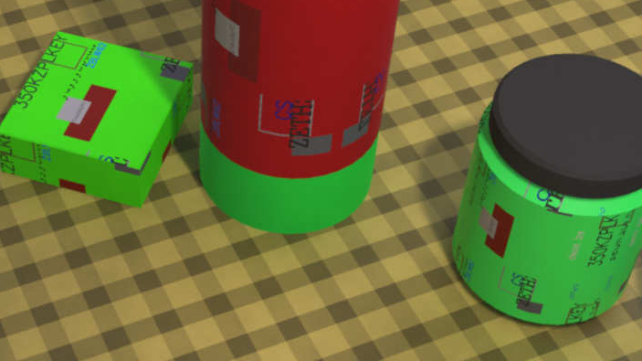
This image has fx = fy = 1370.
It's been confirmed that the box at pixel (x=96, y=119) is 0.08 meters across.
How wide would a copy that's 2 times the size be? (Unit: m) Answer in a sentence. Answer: That comes to 0.16 m.
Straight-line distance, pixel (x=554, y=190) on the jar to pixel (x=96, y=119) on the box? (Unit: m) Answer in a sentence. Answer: In the real scene, pixel (x=554, y=190) on the jar and pixel (x=96, y=119) on the box are separated by 0.223 m, point to point.
